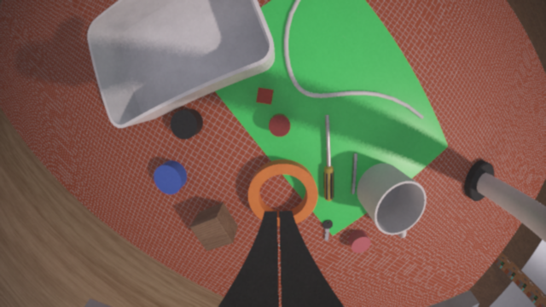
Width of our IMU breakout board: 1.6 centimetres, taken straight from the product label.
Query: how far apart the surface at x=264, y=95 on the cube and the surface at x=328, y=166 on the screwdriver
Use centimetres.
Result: 14.4 centimeters
